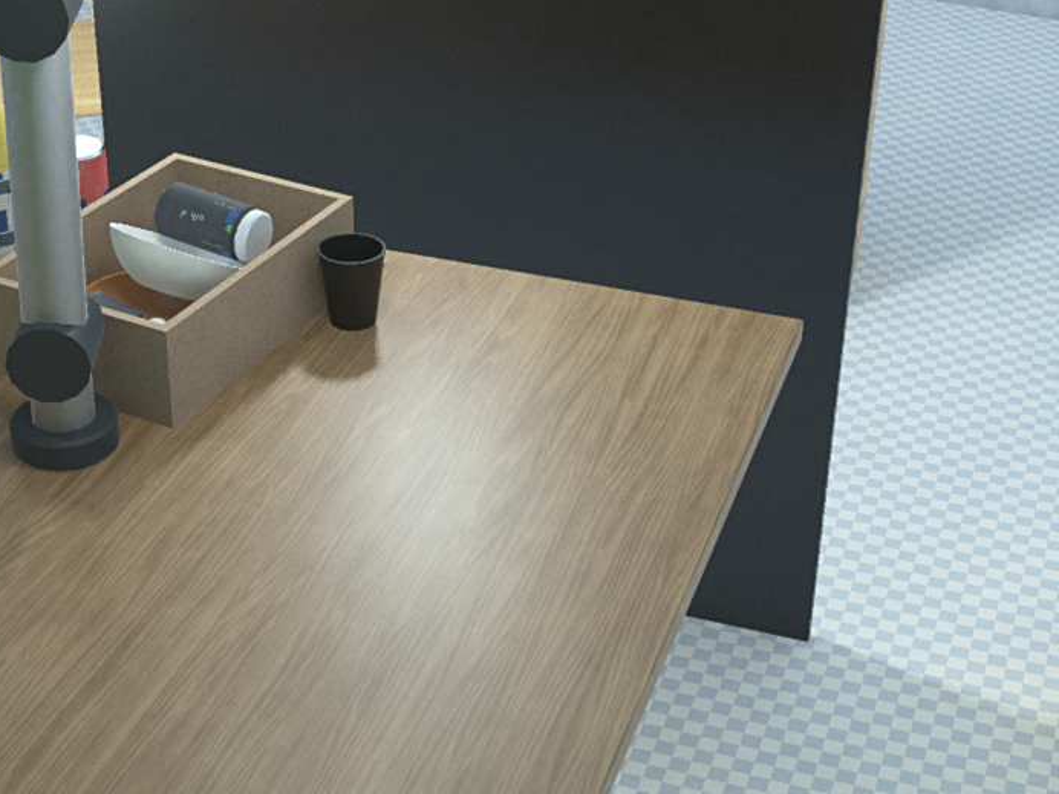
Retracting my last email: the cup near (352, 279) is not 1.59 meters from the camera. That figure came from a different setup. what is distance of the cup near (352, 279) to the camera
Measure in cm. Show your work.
Physical span ~ 6.9 cm
Edges: (323, 286), (382, 276)
Span in pixels = sqrt((382 - 323)**2 + (286 - 276)**2) = 60 px
Focal length ~ 2030 px
Depth = focal length * physical span / span in pixels = 2030 * 6.9 / 60 = 233.4 cm
